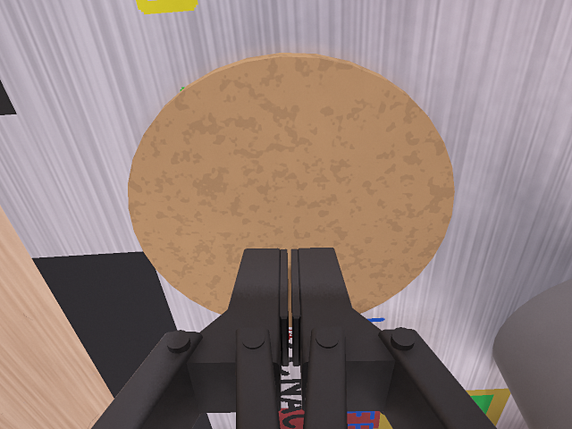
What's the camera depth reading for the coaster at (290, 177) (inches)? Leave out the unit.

4.5

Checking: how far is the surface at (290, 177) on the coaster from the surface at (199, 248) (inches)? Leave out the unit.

1.6

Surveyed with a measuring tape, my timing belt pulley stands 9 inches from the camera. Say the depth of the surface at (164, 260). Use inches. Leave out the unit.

5.2

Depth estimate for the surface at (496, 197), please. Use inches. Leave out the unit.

4.8

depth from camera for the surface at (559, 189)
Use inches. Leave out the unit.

4.8

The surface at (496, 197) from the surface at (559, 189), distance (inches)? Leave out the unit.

0.7

